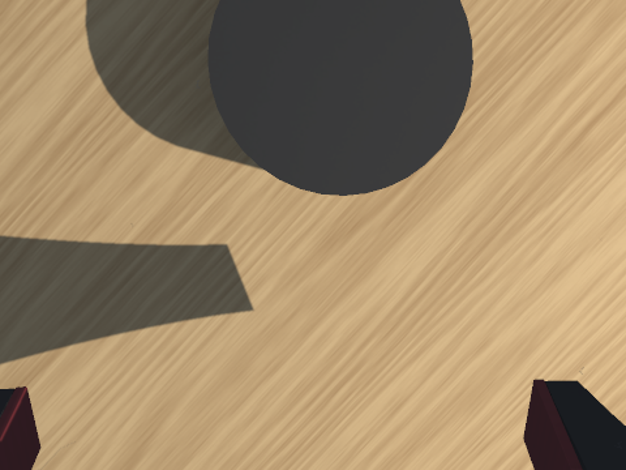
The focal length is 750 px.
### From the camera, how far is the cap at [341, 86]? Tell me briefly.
Looks like 14.6 centimeters.

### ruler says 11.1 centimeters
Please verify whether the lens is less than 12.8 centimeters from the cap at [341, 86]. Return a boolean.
true

